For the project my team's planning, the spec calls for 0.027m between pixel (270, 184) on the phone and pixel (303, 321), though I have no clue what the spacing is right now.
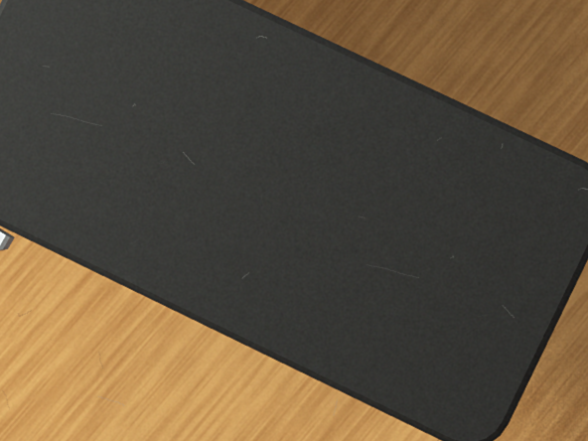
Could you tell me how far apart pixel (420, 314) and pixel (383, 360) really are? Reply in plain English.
In the real scene, pixel (420, 314) and pixel (383, 360) are separated by 0.013m, point to point.

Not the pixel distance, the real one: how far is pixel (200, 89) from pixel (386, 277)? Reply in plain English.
From pixel (200, 89) to pixel (386, 277) it is 0.059m.

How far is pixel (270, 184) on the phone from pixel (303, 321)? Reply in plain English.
As the crow flies, pixel (270, 184) on the phone to pixel (303, 321) is 0.031m.

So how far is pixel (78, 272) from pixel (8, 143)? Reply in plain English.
Measured in 3D, the distance from pixel (78, 272) to pixel (8, 143) is 0.322m.

